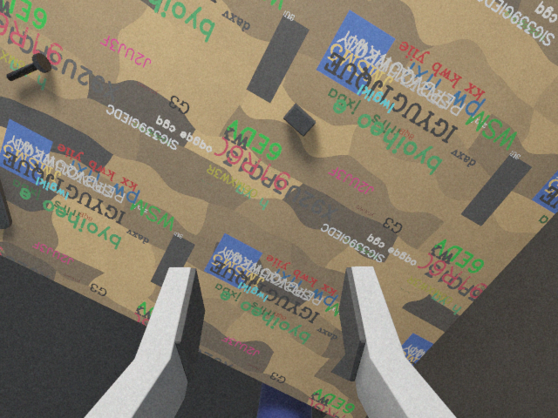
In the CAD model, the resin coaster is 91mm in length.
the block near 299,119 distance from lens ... 384mm
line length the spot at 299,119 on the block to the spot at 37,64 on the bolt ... 274mm
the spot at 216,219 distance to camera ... 451mm
